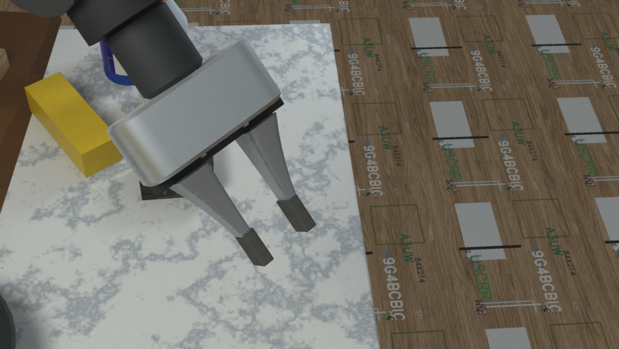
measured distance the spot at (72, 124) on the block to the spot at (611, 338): 119.8 cm
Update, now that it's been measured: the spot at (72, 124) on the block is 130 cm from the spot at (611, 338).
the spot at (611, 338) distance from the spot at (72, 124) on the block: 130 cm
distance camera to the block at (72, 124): 96.7 cm
